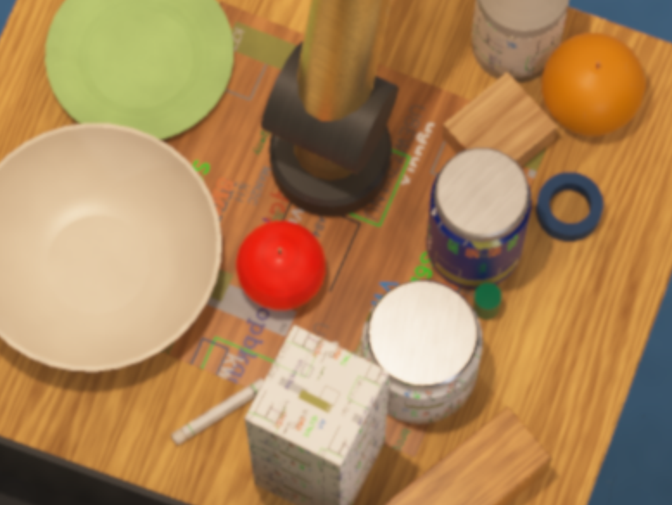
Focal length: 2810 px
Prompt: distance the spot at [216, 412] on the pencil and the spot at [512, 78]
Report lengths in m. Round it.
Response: Roughly 0.3 meters

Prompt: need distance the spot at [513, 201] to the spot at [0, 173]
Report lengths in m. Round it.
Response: Roughly 0.4 meters

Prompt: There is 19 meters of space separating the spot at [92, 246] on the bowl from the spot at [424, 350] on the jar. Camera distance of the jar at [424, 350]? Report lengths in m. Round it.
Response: Roughly 2 meters

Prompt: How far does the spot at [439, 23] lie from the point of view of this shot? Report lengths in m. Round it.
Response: Roughly 2.2 meters

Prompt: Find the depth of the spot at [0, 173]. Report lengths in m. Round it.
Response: Roughly 2.1 meters

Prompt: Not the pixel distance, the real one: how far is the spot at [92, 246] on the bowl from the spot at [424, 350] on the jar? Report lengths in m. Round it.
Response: It looks closer to 0.3 meters, so I'd double-check that 19 meters.

